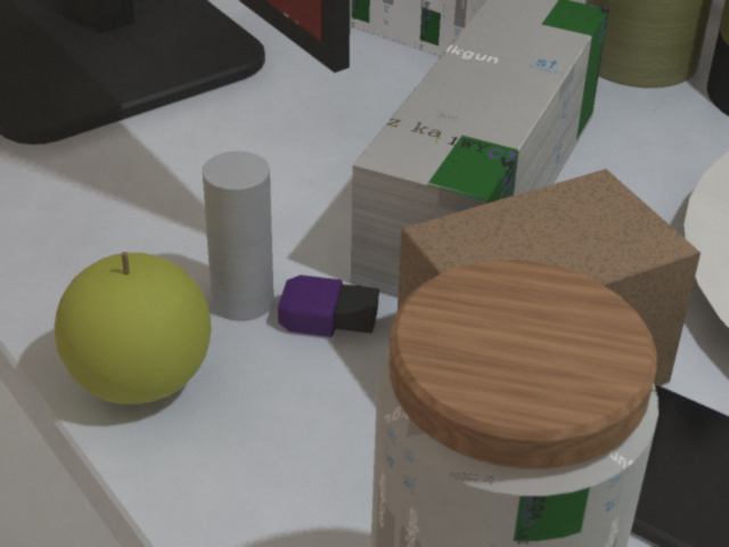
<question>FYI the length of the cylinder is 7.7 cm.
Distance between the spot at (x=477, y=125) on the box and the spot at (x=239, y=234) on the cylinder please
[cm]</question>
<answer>12.1 cm.</answer>
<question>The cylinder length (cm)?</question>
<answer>7.7 cm.</answer>
